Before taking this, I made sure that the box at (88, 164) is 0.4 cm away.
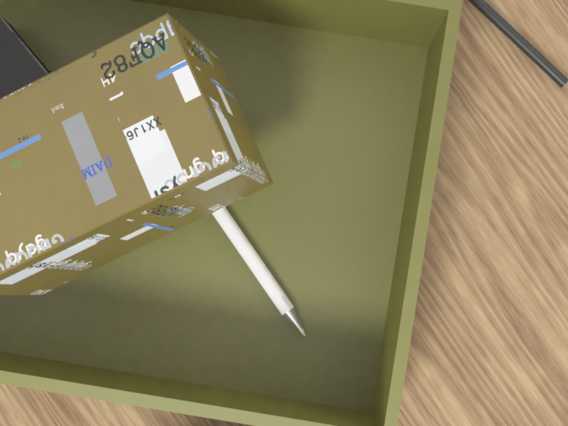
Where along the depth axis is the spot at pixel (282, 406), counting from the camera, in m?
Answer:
0.471 m
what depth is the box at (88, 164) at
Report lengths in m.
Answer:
0.4 cm can't be right. It looks like about 0.397 m.
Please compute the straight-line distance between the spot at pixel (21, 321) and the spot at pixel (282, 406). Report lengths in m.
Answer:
0.143 m
